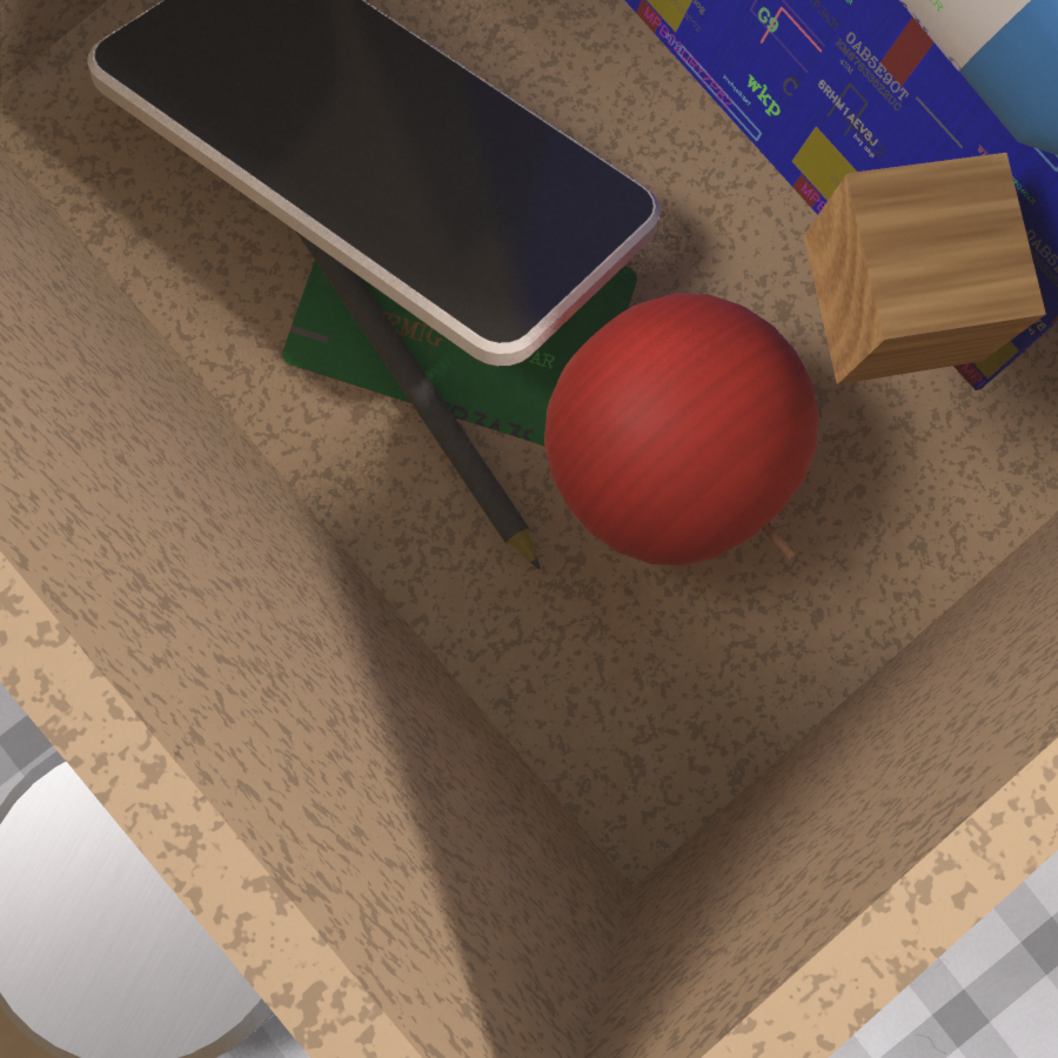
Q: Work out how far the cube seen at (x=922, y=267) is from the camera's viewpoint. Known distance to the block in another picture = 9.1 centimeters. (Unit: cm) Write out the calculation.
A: Real span ≈ 4.8 cm
Endpoints: (816, 288), (1028, 241)
Span in the image = √((1028 - 816)² + (288 - 241)²) = 217 px
Focal length ≈ 1420 px
Distance = focal length × real span / span in the image = 1420 × 4.8 / 217 = 31.4 cm
